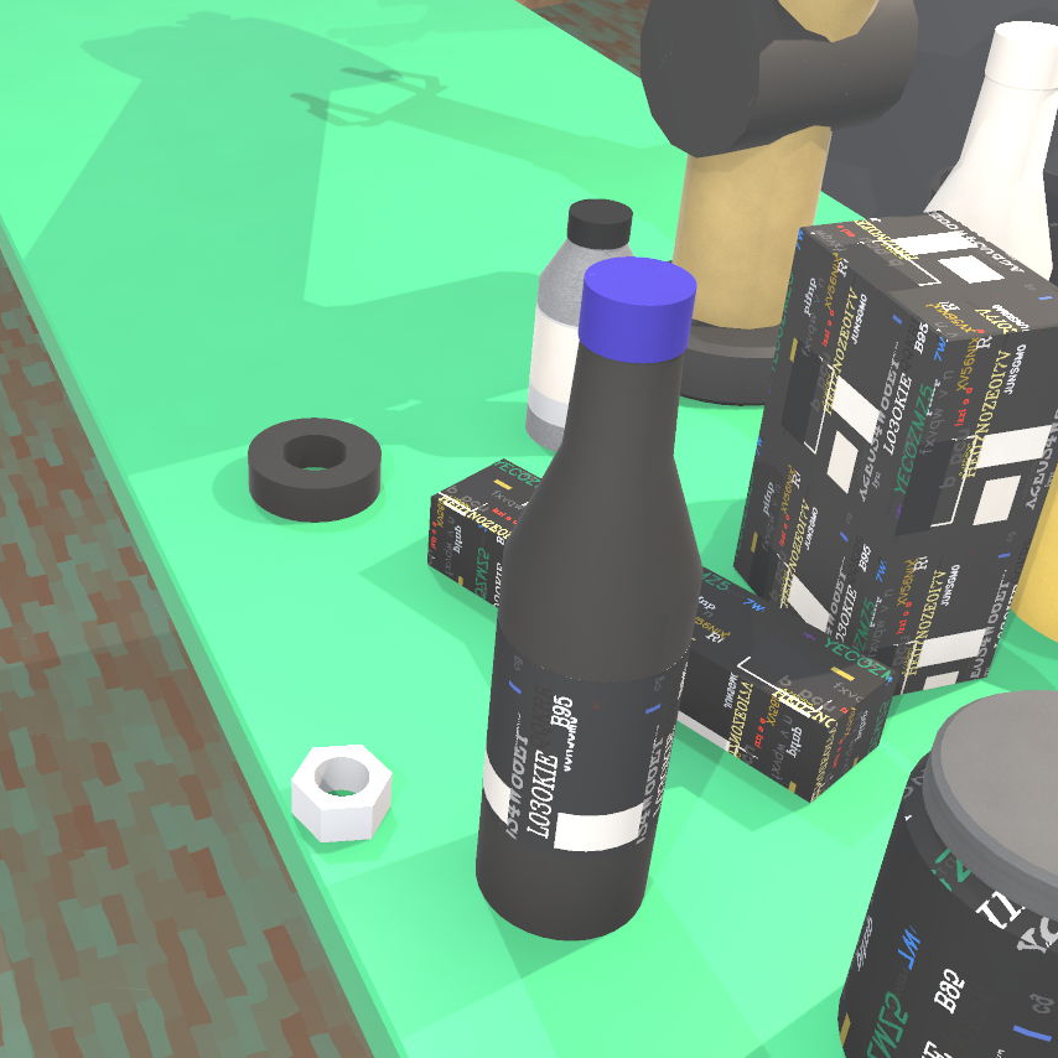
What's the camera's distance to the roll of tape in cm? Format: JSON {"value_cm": 71}
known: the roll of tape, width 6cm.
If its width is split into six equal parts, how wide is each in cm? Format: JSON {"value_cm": 1}
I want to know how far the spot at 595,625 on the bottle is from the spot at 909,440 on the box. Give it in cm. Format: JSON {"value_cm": 17}
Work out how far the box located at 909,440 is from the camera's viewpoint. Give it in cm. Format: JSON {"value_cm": 53}
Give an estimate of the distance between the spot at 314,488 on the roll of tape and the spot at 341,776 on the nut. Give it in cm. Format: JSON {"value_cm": 17}
